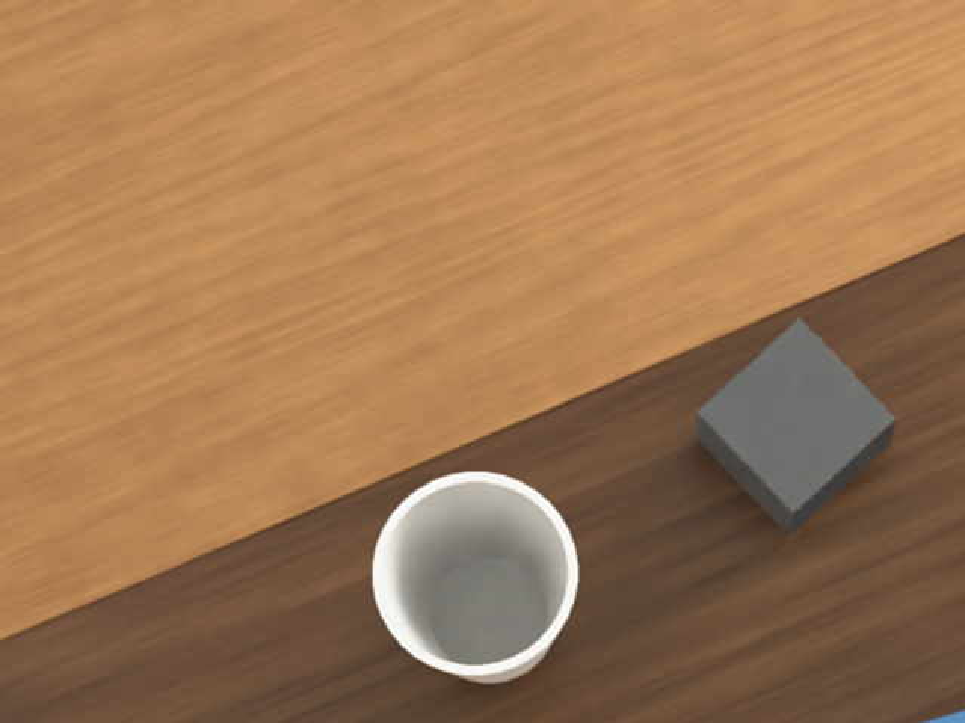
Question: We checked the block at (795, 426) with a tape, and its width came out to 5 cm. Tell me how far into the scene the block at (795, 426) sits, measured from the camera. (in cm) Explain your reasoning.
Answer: Actual size ≈ 5.0 cm (given)
Edge pixels: (737, 480), (851, 373)
Size in pixels = √((851 - 737)² + (480 - 373)²) = 156 px
Focal length ≈ 4220 px
Depth = focal length · actual size / size in pixels = 4220 · 5.0 / 156 = 135.3 cm
